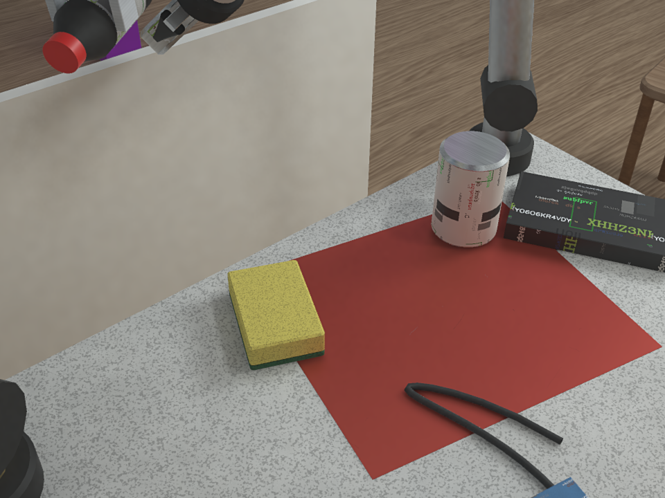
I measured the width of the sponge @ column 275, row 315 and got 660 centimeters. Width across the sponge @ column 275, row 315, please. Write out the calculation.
660 centimeters can't be right, so I'll go by the picture.
Distance ≈ 77.1 cm
Endpoints: (237, 324), (312, 303)
Size in the image = sqrt((312 - 237)^2 + (324 - 303)^2) = 78 px
Focal length ≈ 820 px
Actual size = distance * size in the image / focal length = 77.1 * 78 / 820 = 7.3 cm
